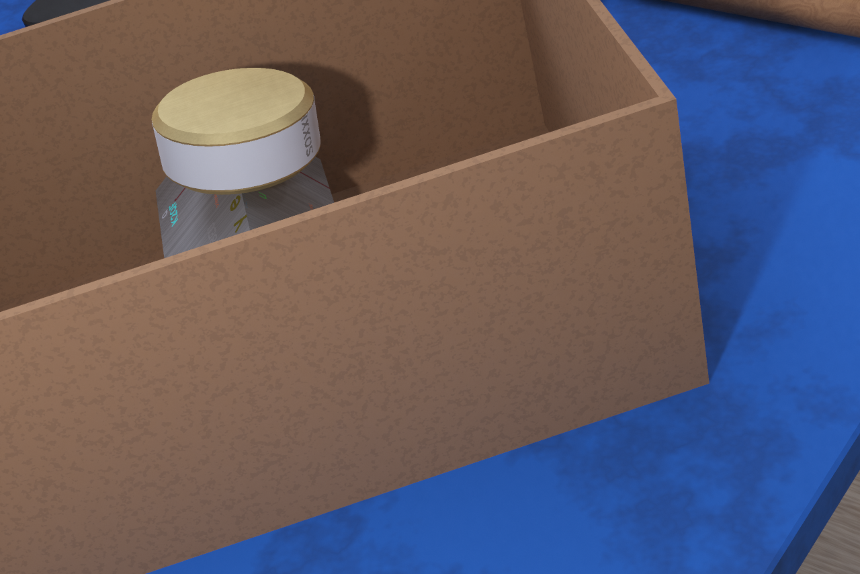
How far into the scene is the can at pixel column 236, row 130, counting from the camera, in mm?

651 mm.

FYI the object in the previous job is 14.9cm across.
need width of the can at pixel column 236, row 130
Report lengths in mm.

82 mm.

